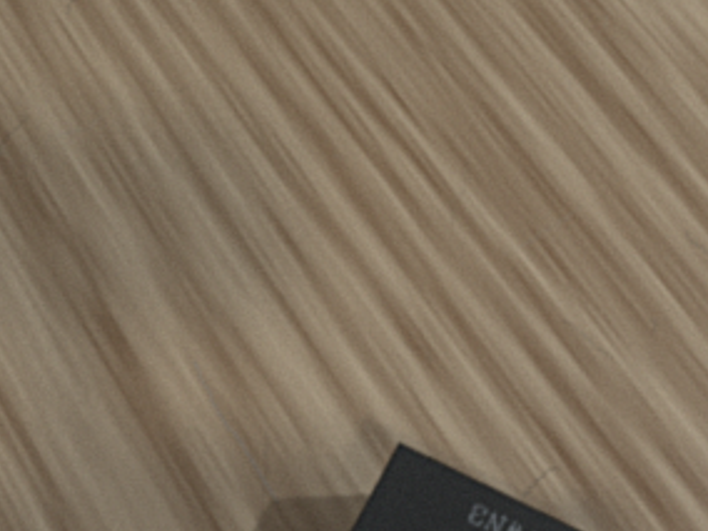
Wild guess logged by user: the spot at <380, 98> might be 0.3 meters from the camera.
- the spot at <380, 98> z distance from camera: 0.283 meters.
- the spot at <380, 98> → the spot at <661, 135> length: 0.066 meters.
